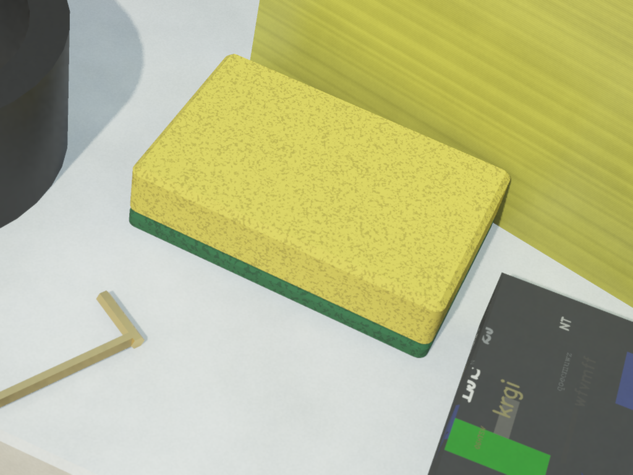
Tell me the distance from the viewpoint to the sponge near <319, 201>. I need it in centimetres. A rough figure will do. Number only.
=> 36
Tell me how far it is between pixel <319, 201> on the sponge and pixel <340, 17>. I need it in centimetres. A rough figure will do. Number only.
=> 7
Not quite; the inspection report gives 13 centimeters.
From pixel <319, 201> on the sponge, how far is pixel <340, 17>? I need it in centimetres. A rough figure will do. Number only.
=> 13
